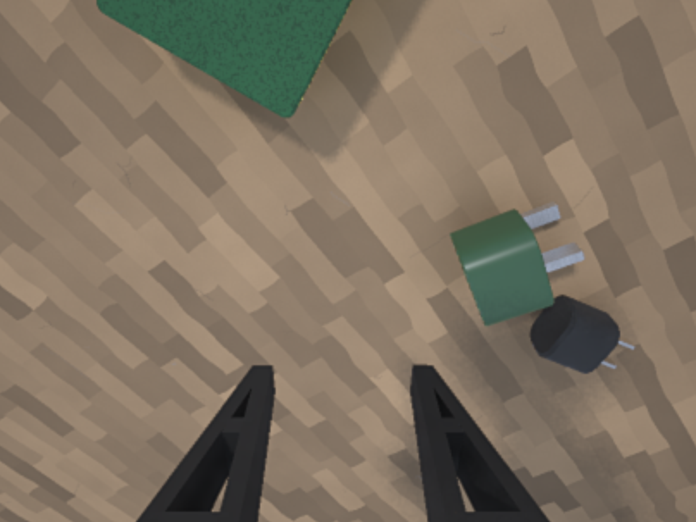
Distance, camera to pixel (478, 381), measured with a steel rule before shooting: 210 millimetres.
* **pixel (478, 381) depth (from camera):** 210 millimetres.
